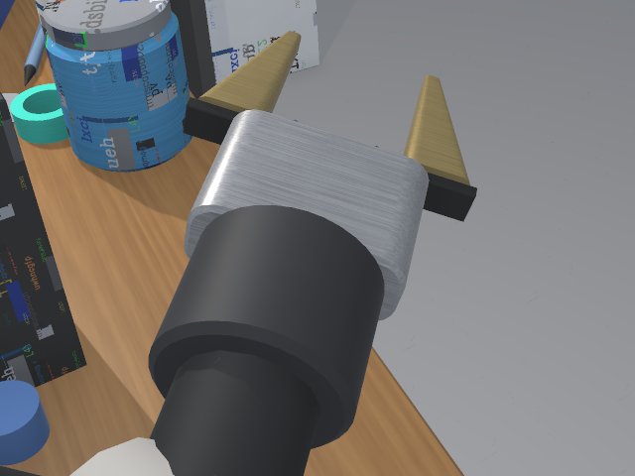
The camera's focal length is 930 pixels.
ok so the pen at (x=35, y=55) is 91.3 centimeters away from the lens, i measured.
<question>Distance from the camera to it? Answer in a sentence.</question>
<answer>It's 91.3 centimeters away.</answer>
